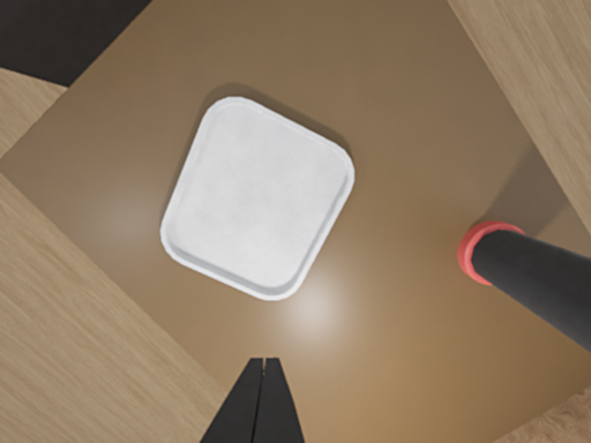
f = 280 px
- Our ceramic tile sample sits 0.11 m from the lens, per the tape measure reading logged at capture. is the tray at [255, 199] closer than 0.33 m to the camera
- No.
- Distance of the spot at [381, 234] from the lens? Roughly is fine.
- 0.41 m.
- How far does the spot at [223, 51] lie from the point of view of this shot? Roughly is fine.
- 0.35 m.
